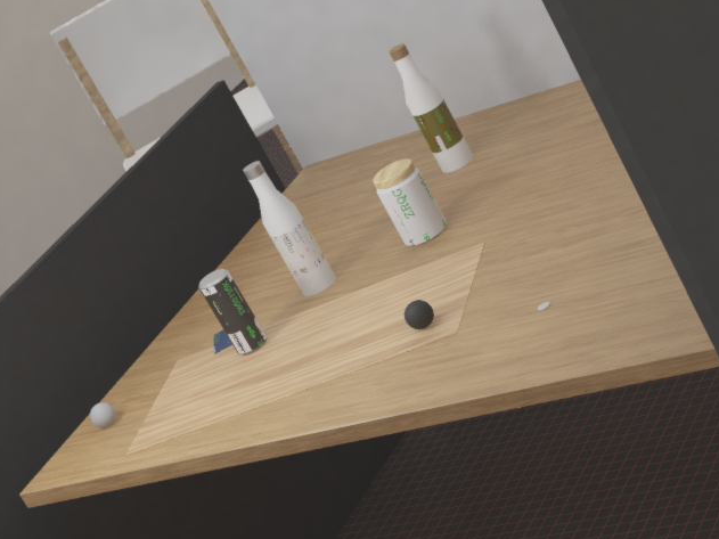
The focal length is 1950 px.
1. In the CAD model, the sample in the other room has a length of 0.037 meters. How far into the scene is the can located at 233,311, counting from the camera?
3.03 meters
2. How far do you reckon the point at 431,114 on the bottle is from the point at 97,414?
0.76 meters
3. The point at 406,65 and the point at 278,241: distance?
0.4 meters
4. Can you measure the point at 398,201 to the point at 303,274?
0.2 meters
